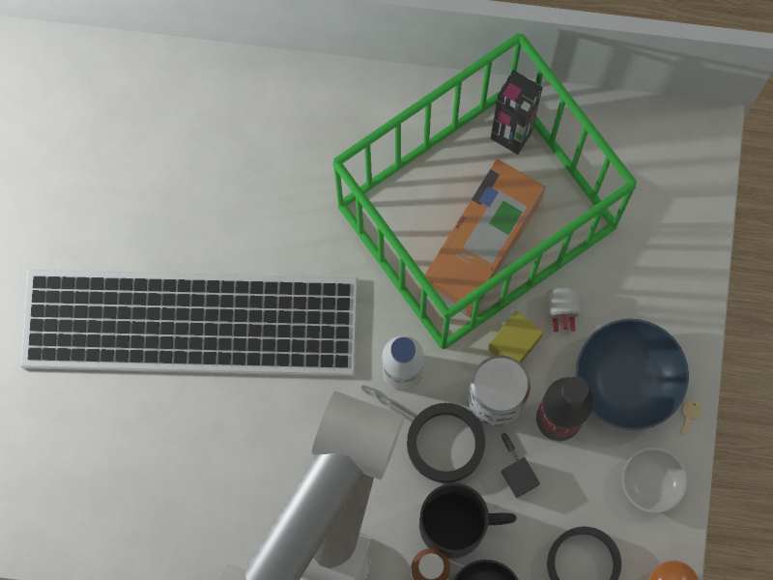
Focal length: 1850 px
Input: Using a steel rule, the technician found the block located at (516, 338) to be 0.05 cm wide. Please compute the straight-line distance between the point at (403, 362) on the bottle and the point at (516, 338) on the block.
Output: 0.18 meters
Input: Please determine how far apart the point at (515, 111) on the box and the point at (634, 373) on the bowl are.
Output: 0.38 meters
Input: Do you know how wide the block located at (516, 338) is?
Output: I think there's been a mix-up: it looks like 0.05 meters, not 0.05 cm.
